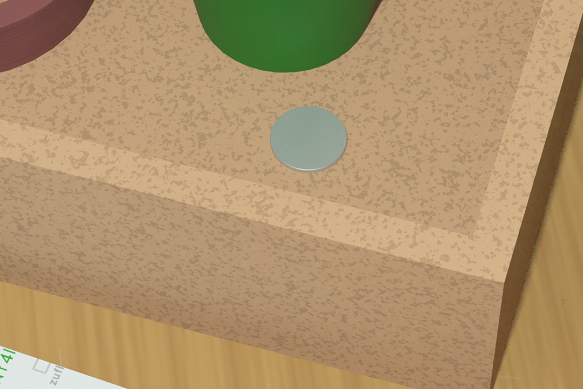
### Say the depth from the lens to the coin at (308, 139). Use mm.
805

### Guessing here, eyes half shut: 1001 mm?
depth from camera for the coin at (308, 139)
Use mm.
805

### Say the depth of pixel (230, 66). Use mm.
823

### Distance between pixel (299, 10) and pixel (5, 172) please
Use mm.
116

